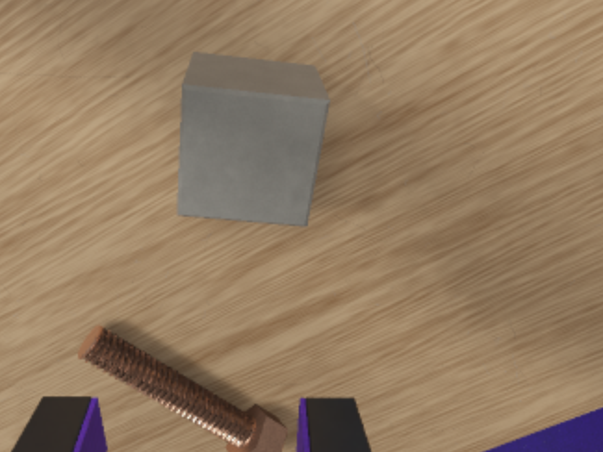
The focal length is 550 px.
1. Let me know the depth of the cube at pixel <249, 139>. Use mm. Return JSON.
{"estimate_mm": 192}
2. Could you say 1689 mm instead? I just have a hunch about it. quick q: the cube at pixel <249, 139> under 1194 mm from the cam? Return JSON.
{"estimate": true}
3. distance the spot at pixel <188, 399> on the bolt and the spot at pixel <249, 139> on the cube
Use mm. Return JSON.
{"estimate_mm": 163}
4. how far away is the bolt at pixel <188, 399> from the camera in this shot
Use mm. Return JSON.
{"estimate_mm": 290}
